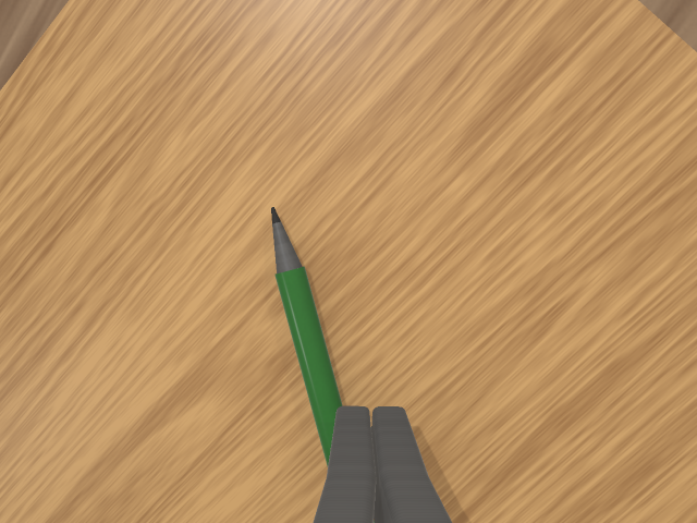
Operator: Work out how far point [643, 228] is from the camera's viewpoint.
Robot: In camera coordinates, point [643, 228] has a depth of 0.122 m.
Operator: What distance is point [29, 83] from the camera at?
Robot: The camera sees point [29, 83] at a depth of 0.142 m.
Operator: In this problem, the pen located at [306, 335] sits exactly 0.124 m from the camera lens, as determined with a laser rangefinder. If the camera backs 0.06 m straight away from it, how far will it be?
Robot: That would be 0.184 m.
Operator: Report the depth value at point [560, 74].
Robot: Point [560, 74] is at a depth of 0.119 m.
